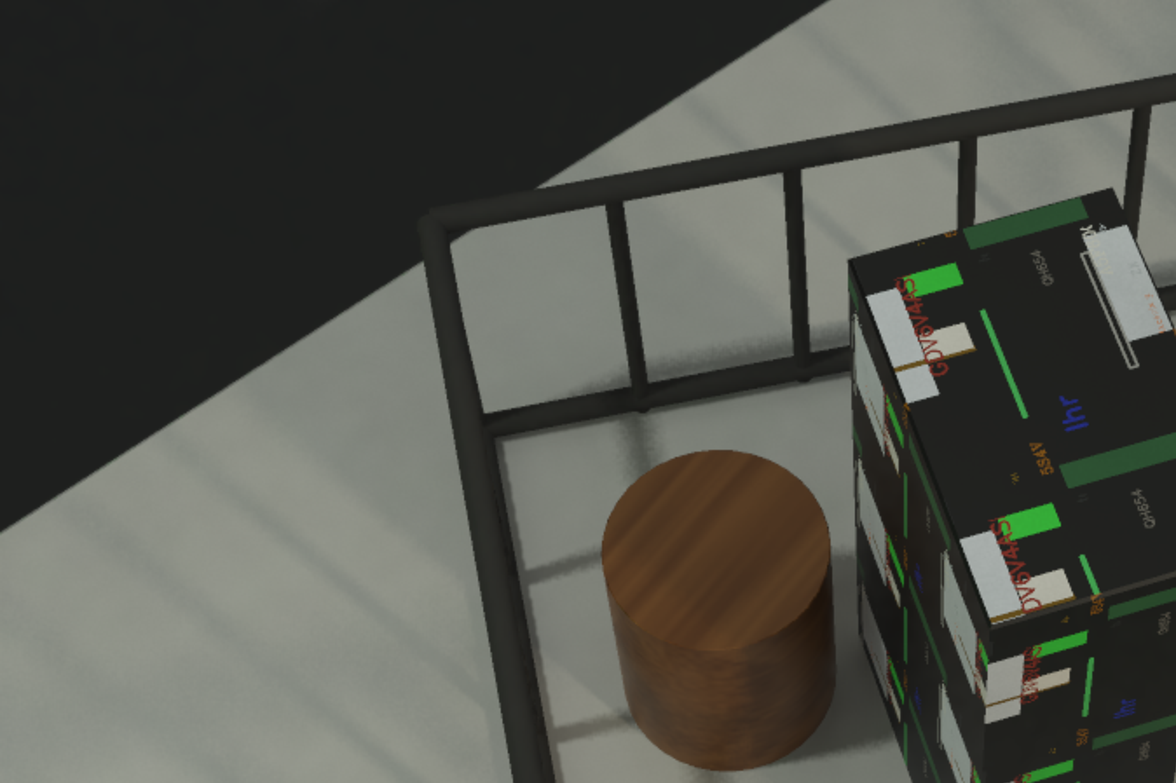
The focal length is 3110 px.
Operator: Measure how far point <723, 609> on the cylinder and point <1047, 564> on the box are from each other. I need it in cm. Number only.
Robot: 14.3
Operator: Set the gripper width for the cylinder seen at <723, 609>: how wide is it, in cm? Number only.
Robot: 5.6
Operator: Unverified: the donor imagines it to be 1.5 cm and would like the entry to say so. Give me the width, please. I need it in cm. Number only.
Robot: 5.6
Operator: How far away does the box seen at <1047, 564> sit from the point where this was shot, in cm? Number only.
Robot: 65.2
